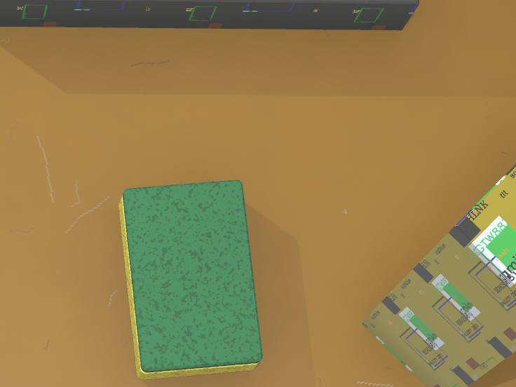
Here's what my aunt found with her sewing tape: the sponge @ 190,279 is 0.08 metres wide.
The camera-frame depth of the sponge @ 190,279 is 1.61 metres.
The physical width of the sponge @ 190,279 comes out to 0.08 metres.
